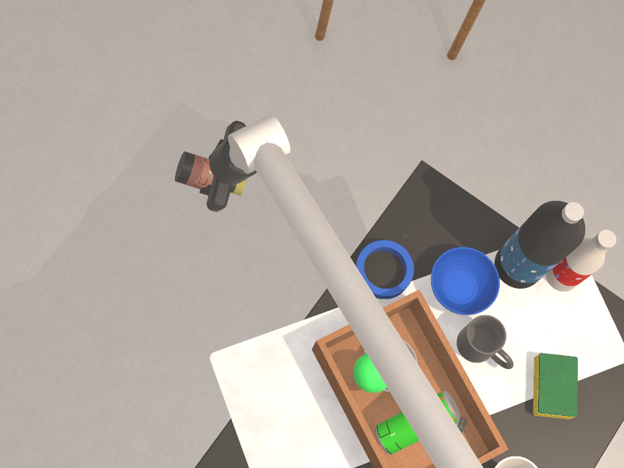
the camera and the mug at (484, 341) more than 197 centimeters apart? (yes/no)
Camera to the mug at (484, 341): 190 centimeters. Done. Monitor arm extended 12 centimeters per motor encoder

no

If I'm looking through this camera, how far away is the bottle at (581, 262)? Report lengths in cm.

181

